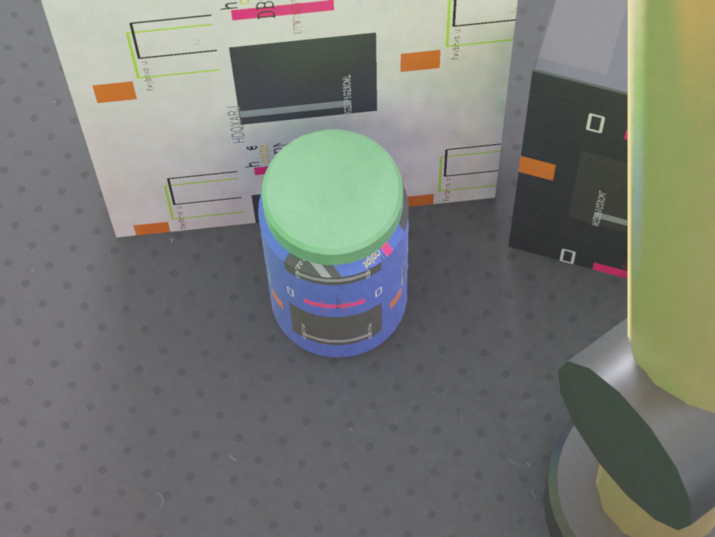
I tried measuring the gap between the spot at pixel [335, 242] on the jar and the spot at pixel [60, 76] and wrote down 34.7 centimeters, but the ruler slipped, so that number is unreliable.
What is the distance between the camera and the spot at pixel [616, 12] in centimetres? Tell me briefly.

Somewhere near 77.2 centimeters.

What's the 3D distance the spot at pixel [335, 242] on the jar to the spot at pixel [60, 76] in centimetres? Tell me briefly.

Around 25.5 centimeters, point to point.

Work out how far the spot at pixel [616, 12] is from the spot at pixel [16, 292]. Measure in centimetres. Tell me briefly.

Roughly 34.5 centimeters in a straight line.

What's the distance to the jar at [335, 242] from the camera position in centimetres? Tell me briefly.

Around 78.6 centimeters.

